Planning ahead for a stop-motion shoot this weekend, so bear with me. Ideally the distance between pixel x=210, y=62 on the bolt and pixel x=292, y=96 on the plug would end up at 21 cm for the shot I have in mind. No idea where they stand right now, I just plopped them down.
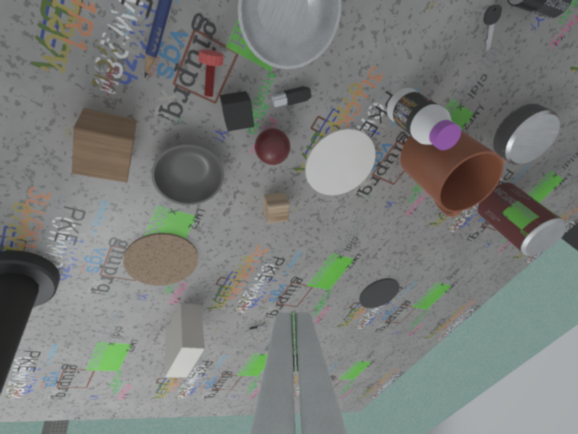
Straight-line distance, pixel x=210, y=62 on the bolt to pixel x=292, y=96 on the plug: 9.8 cm.
